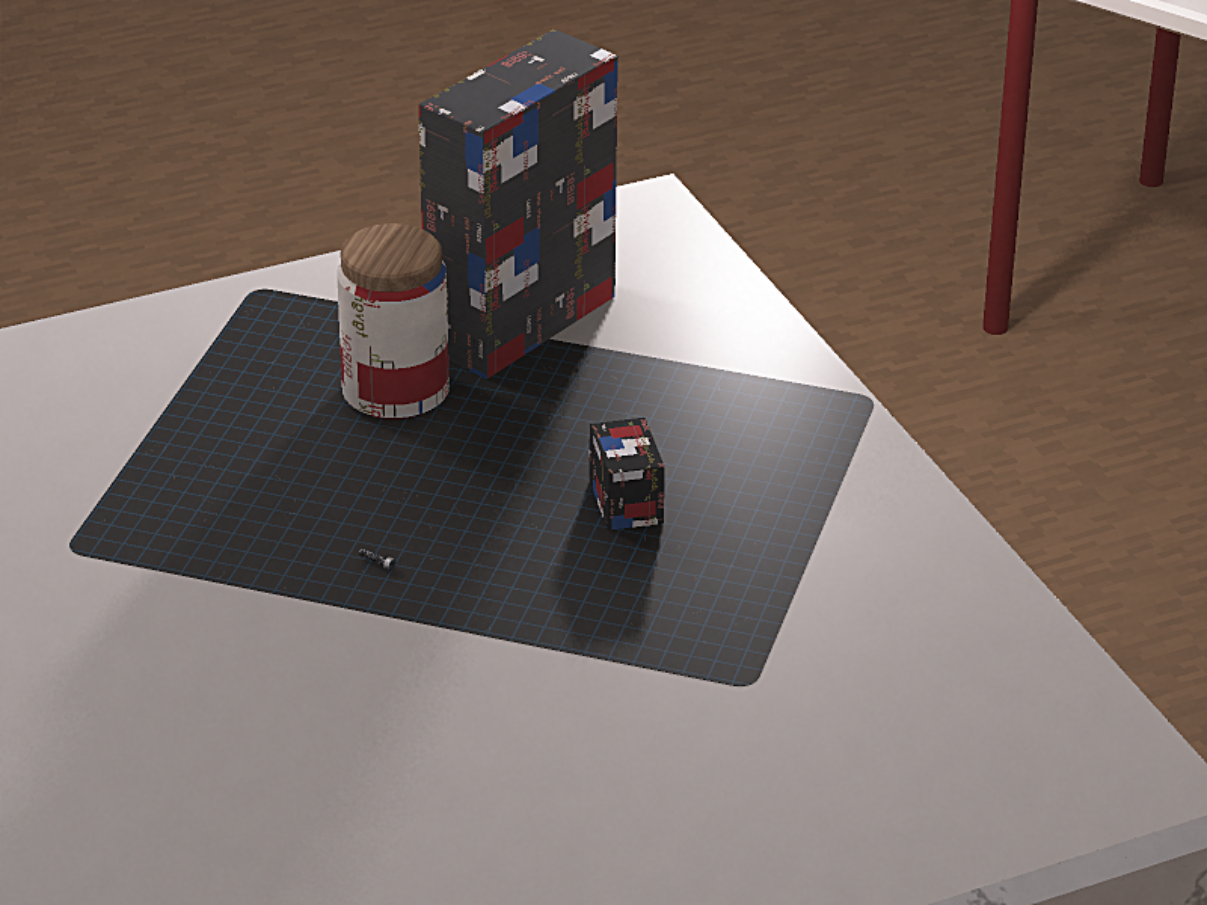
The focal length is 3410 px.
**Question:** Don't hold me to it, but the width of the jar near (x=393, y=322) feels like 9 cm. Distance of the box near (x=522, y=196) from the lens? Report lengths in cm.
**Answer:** 251

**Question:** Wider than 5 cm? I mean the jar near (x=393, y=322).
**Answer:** Yes

